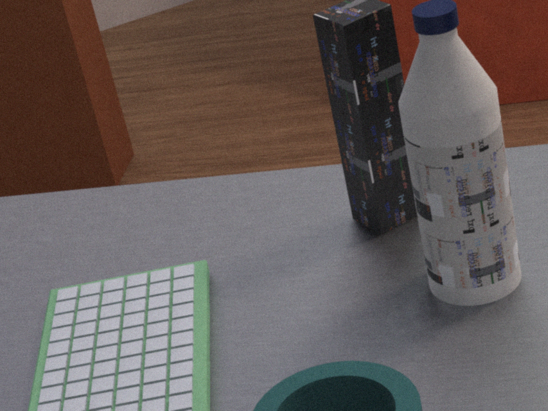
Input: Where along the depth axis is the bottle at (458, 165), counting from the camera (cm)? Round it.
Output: About 94 centimetres.
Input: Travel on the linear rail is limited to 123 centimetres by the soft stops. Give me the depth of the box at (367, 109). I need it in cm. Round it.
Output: About 105 centimetres.
